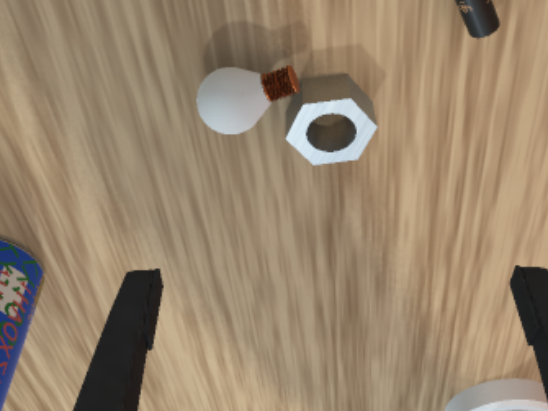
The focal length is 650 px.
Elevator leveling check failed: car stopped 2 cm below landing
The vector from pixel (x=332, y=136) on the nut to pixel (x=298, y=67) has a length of 4.1 cm.
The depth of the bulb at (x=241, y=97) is 28.7 cm.
